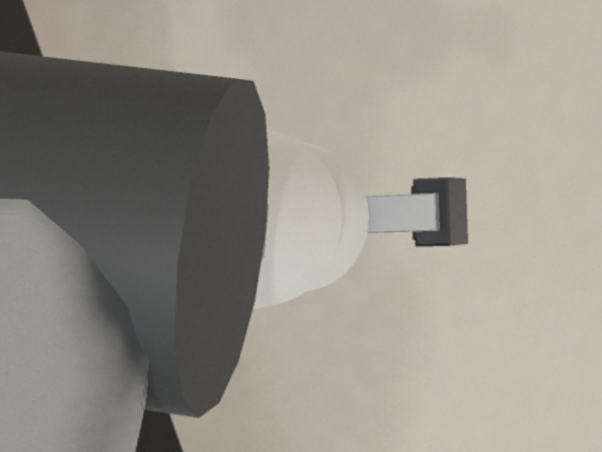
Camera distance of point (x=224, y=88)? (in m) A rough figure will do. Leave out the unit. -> 0.36
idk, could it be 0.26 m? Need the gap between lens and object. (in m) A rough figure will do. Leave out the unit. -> 0.36
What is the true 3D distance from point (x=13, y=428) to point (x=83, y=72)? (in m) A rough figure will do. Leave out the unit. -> 0.11
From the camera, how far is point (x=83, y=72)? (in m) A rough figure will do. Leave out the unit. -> 0.36
